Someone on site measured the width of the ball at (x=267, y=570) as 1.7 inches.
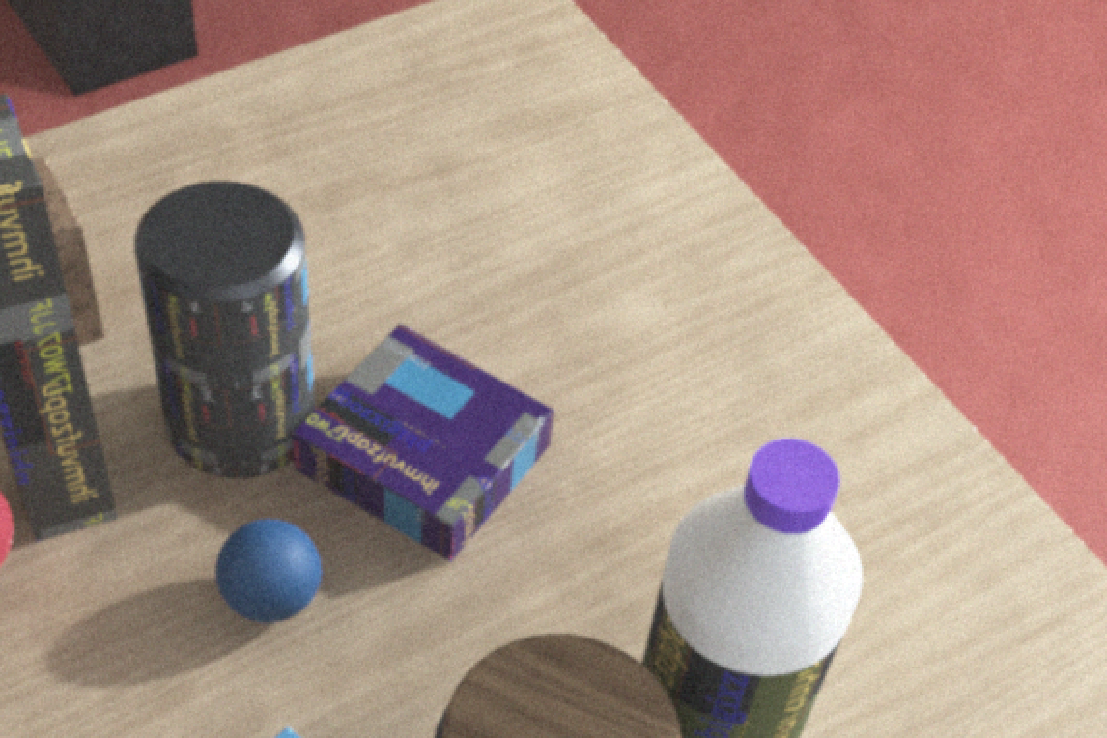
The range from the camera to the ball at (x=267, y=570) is 27.8 inches.
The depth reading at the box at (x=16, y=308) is 25 inches.
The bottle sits 23.7 inches from the camera.
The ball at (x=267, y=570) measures 1.7 inches across.
